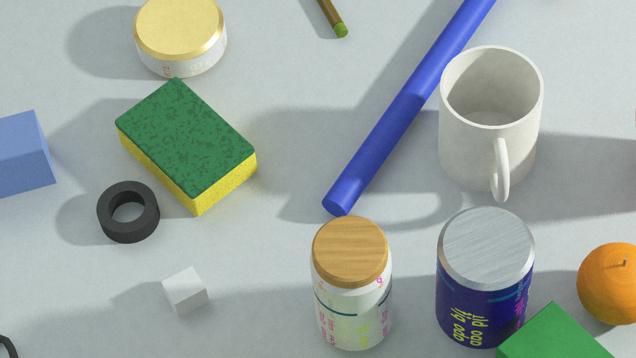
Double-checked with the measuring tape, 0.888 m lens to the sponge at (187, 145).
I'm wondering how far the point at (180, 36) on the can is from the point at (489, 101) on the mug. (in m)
0.216 m
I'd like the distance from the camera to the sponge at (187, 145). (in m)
0.888 m
